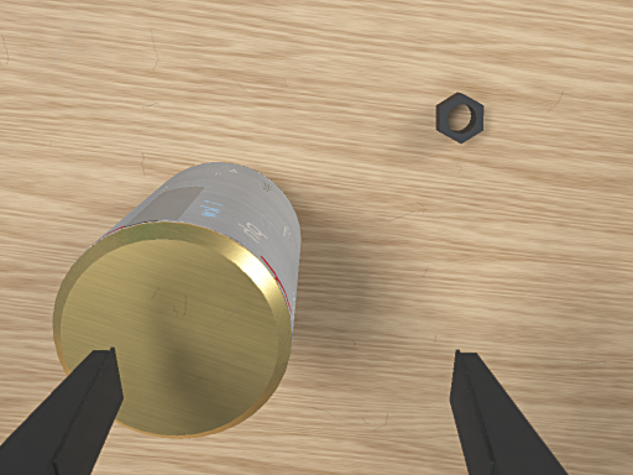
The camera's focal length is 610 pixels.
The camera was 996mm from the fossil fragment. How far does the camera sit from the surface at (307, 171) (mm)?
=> 283mm from the camera.
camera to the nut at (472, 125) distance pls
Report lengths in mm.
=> Estimated at 268mm.
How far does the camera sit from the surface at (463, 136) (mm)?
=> Estimated at 268mm.
